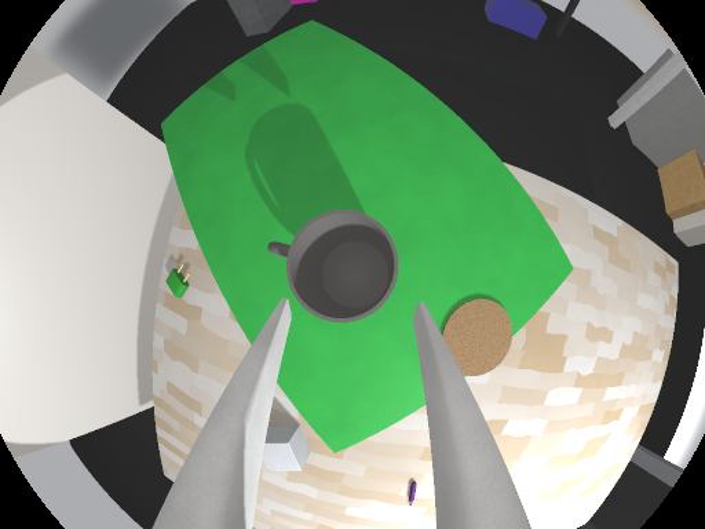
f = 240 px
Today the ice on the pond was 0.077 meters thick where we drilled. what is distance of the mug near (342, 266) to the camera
Roughly 0.266 meters

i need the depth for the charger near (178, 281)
Roughly 0.276 meters

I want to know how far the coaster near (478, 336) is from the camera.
Roughly 0.241 meters

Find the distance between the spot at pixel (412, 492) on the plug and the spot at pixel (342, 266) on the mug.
Roughly 0.324 meters

